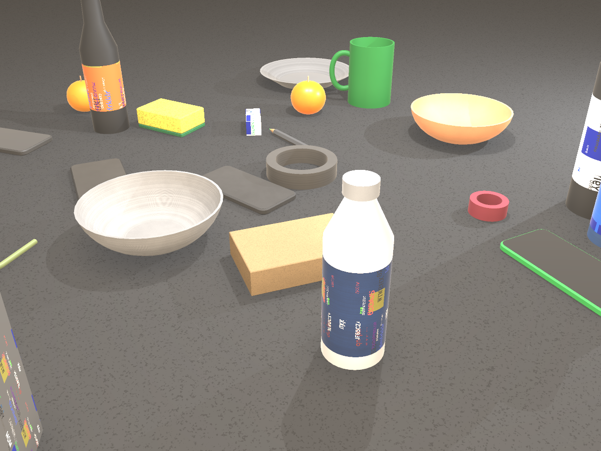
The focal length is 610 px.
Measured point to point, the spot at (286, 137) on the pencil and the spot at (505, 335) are 528 mm apart.
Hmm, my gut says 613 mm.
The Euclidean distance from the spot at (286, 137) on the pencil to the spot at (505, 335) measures 528 mm.
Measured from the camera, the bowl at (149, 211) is 771 mm away.
